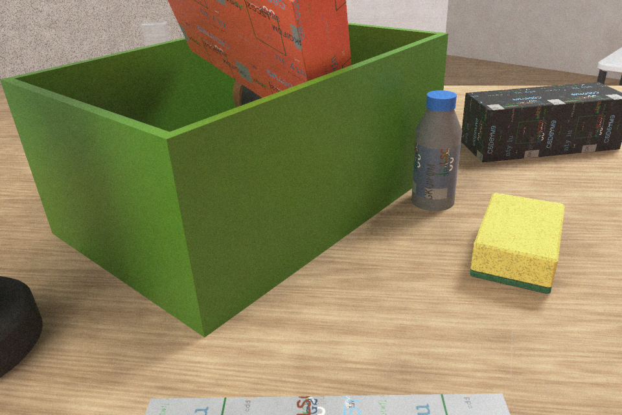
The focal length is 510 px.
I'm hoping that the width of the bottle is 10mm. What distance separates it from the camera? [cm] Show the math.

True size: about 4.7 cm
Opposite edges: (414, 148), (459, 152)
Size in the image = sqrt((459 - 414)^2 + (152 - 148)^2) = 45 px
Distance = focal length * true size / size in the image = 510 * 4.7 / 45 = 53.3 cm
